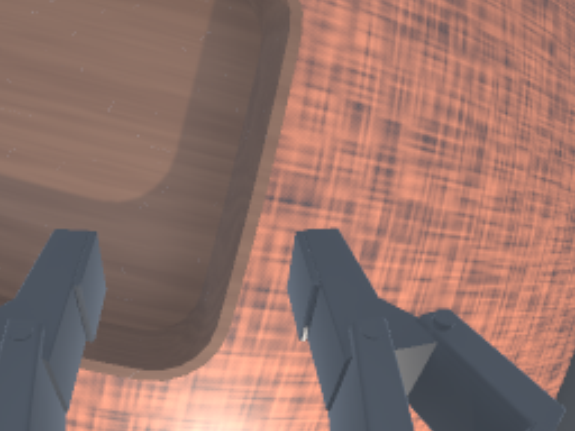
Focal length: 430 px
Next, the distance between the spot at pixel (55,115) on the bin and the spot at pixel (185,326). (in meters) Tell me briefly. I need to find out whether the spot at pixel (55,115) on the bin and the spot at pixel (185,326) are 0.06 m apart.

~0.14 m

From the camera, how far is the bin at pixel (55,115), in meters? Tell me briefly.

0.2 m.

